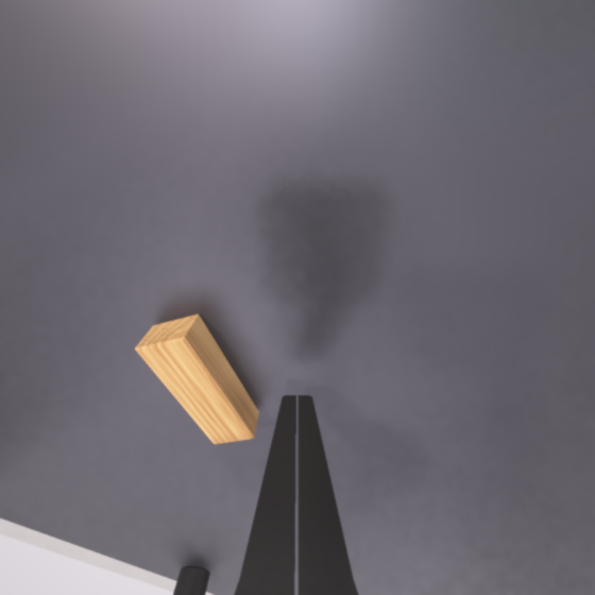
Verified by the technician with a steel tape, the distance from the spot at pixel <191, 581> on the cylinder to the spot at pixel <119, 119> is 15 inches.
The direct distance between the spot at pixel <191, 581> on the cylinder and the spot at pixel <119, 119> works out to 15 inches.
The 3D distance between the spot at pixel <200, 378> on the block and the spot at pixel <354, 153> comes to 3.6 inches.
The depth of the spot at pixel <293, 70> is 2.6 inches.
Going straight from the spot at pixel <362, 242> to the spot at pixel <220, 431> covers 3.9 inches.
